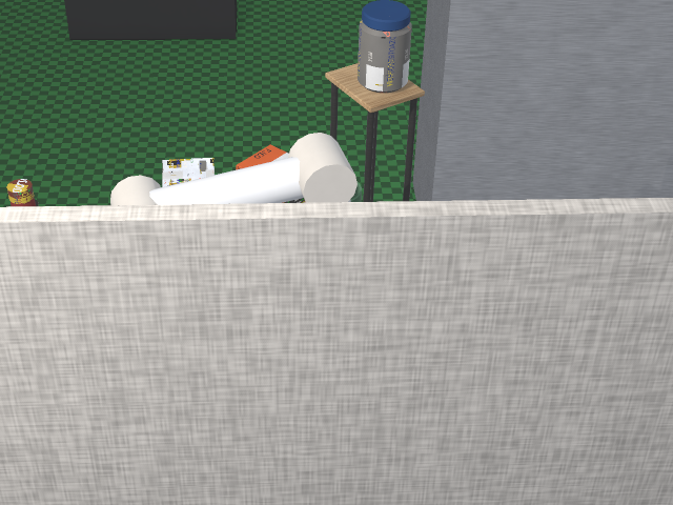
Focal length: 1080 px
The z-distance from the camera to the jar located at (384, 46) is 131 centimetres.
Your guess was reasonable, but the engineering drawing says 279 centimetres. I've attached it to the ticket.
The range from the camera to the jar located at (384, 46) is 279 centimetres.
